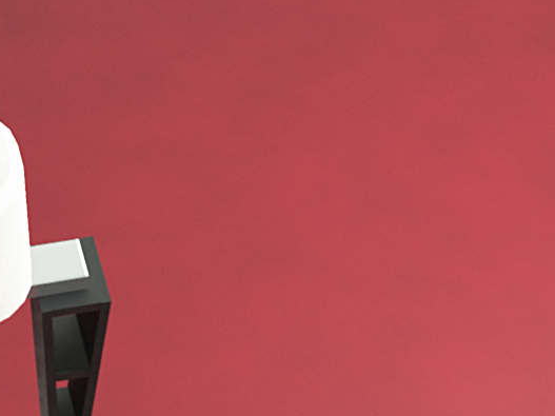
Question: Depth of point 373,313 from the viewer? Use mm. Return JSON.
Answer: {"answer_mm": 1449}

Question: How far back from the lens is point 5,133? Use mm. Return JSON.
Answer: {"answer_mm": 698}

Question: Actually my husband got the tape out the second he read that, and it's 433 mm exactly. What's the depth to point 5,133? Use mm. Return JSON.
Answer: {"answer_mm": 433}

